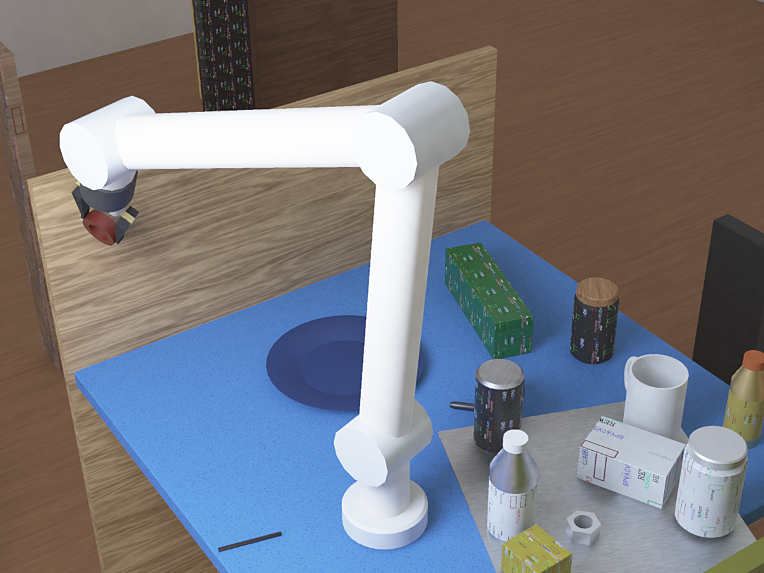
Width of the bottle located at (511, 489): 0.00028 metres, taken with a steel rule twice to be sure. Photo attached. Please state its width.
About 0.06 metres, going by the photo. Is 0.00028 metres a typo?
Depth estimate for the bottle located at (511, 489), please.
1.54 metres
